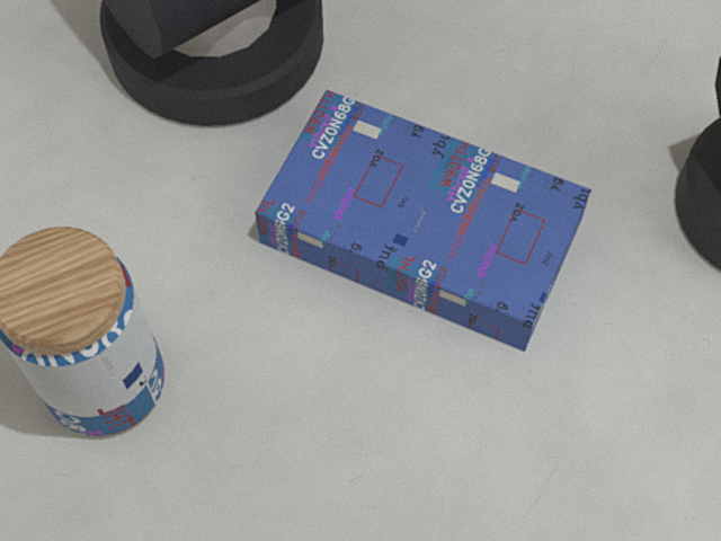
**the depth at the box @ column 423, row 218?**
25.5 inches

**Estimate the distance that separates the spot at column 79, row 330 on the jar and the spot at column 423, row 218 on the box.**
8.3 inches

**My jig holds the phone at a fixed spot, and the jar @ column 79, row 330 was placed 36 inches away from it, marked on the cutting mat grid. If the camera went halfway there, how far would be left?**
18 inches

